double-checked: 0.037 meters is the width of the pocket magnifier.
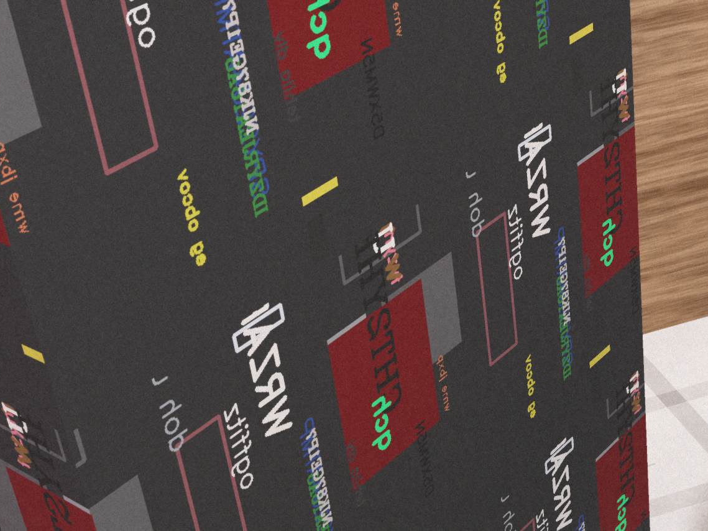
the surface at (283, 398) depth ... 0.274 meters.
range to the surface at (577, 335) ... 0.36 meters.
